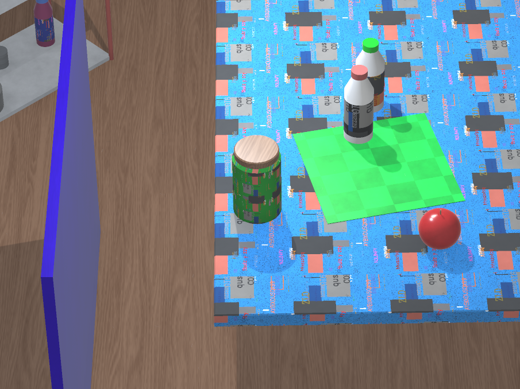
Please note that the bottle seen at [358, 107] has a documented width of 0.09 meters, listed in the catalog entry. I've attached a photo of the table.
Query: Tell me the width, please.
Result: 0.09 meters
